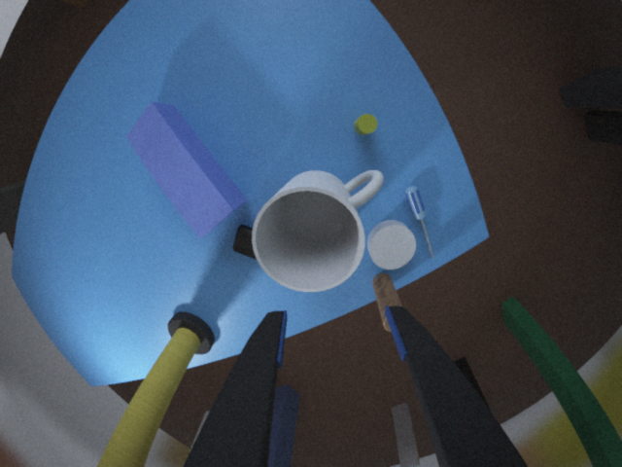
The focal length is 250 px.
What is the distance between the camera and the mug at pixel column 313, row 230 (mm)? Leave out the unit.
300
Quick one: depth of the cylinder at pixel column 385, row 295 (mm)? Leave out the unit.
272
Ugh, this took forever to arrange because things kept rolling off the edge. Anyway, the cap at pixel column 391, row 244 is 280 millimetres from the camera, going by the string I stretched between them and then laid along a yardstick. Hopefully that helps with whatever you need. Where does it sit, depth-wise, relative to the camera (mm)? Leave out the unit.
280
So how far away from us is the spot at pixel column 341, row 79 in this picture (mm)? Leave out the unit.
237
